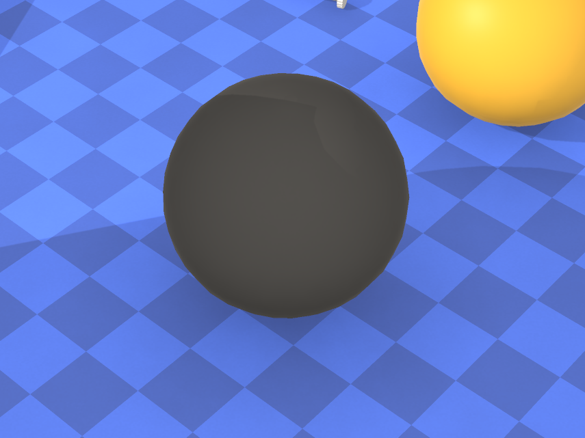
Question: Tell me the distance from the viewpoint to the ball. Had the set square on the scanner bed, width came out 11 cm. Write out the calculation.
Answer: Actual size ≈ 6.5 cm
Opposite edges: (163, 195), (408, 195)
Apparent size = 408 − 163 = 245 px
Focal length ≈ 1300 px
Distance from the camera = focal length × actual size / apparent size = 1300 × 6.5 / 245 = 34.5 cm
